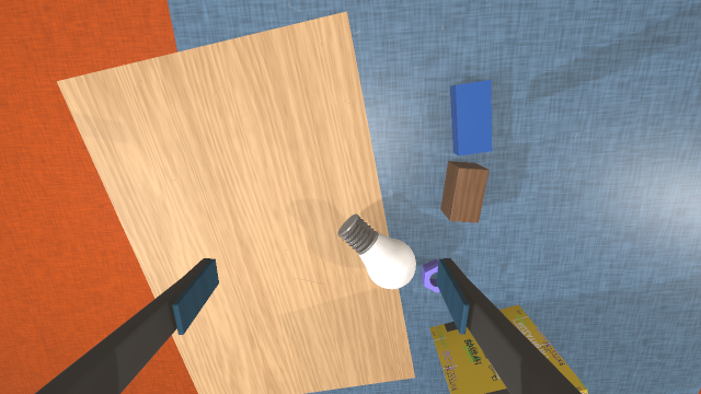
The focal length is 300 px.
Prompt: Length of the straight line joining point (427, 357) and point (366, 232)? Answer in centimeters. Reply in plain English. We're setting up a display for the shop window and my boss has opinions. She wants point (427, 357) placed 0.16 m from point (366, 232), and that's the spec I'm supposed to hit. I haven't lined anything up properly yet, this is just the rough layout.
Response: Point (427, 357) and point (366, 232) are 17.7 cm apart.

